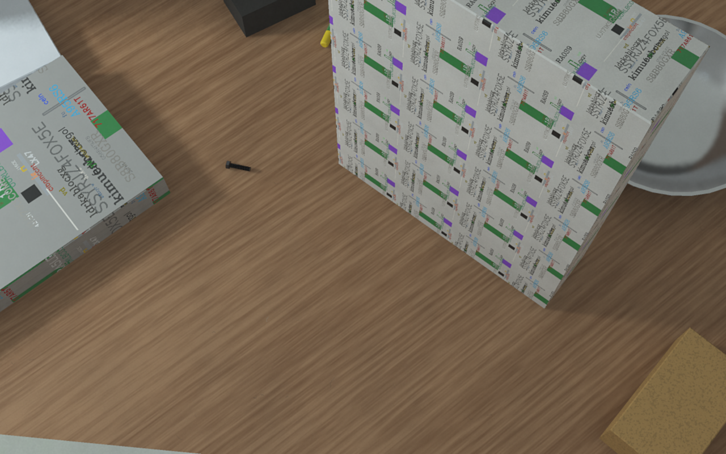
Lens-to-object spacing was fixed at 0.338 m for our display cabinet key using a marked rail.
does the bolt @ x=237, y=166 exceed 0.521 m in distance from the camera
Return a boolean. True
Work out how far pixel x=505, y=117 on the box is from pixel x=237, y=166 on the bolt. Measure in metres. Approx. 0.287 m
